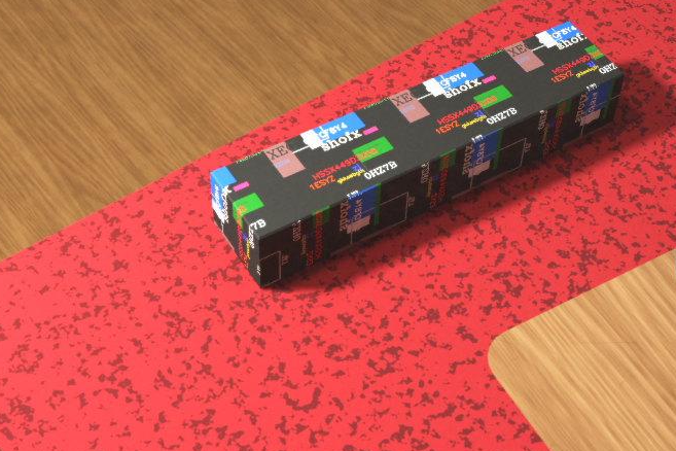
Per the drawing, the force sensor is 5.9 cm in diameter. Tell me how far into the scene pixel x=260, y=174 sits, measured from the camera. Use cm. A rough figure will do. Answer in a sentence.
Pixel x=260, y=174 has a depth from the camera of 57 cm.

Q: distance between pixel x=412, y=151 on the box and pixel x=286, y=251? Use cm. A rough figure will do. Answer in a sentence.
A string stretched from pixel x=412, y=151 on the box to pixel x=286, y=251 would measure 7 cm.

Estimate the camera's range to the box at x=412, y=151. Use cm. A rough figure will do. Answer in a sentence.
The distance between the lens and the box at x=412, y=151 is 59 cm.

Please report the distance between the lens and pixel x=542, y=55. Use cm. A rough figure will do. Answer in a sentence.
The depth of pixel x=542, y=55 is 63 cm.

